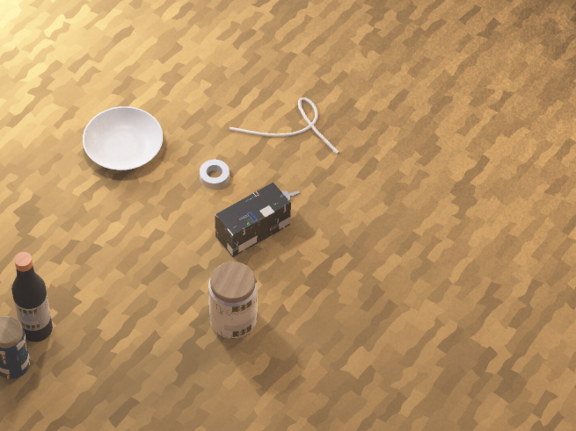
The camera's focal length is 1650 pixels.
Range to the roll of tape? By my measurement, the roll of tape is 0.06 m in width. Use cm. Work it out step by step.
Real size ≈ 6.0 cm, as given
Edges: (200, 174), (229, 174)
Size in the image = 229 - 200 = 29 px
Depth = focal length × real size / size in the image = 1650 × 6.0 / 29 = 341.4 cm
